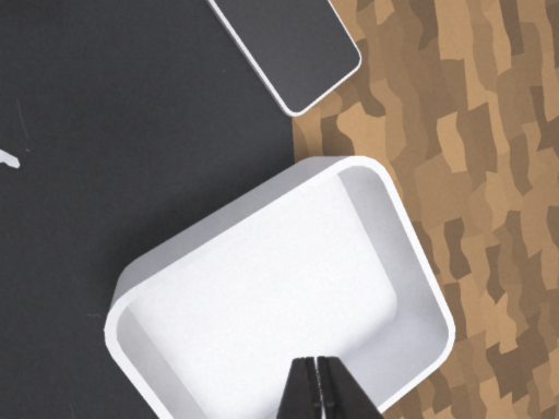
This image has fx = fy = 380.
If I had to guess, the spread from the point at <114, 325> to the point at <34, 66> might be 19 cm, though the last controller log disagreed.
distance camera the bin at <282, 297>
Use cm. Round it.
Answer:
29
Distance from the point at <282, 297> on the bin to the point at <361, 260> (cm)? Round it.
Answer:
7
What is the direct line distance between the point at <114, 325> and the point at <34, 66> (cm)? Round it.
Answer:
16
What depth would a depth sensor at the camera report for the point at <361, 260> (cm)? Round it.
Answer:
31
